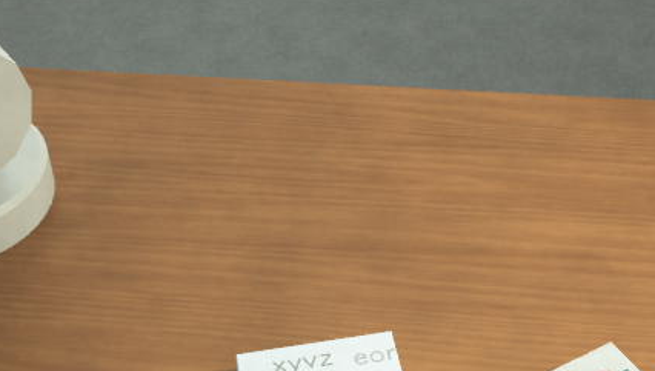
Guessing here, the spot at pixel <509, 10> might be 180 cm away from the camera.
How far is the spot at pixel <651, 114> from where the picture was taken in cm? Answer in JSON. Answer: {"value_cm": 97.5}
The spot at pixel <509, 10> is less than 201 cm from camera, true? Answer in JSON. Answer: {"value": false}
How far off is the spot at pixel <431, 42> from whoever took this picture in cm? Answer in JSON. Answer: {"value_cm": 238.7}
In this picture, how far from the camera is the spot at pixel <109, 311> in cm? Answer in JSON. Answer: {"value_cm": 85.2}
